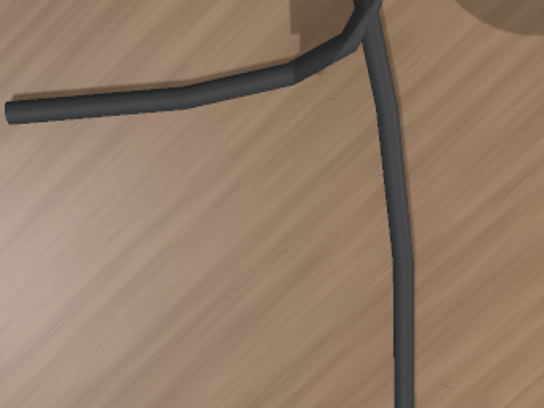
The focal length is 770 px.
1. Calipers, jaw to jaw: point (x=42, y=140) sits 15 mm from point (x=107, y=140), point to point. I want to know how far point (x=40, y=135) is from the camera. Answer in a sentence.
The range from the camera to point (x=40, y=135) is 184 mm.
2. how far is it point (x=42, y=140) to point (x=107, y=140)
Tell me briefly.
Straight-line distance, point (x=42, y=140) to point (x=107, y=140): 15 mm.
